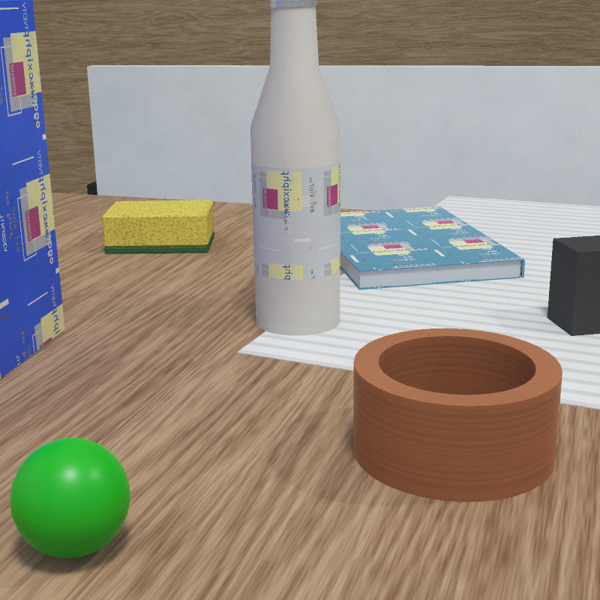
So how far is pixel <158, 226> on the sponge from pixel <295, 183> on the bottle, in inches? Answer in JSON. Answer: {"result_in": 10.4}
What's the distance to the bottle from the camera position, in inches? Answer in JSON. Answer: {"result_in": 23.7}
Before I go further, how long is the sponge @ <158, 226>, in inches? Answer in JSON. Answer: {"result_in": 4}
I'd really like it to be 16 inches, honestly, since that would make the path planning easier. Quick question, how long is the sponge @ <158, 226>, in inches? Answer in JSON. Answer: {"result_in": 4}
